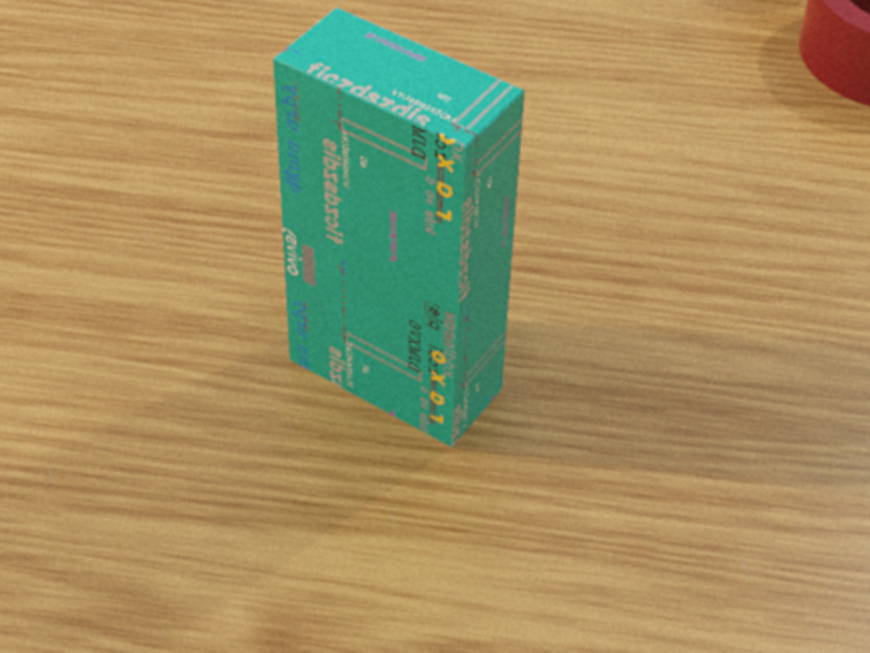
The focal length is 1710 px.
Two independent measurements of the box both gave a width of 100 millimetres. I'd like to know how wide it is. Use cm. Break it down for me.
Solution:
Actual span ≈ 10.0 cm (your figure)
There's nothing to calculate: the width is 10.0 cm.
